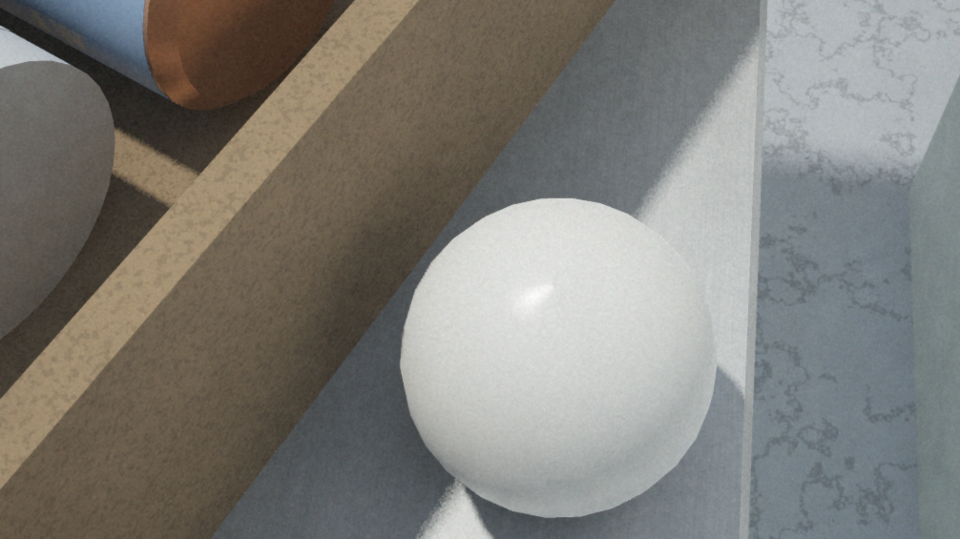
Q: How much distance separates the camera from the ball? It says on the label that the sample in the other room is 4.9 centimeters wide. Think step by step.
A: Real span ≈ 5.4 cm
Endpoints: (406, 395), (711, 319)
Span in the image = sqrt((711 - 406)^2 + (395 - 319)^2) = 314 px
Focal length ≈ 1340 px
Depth = focal length * real span / span in the image = 1340 * 5.4 / 314 = 23.0 cm
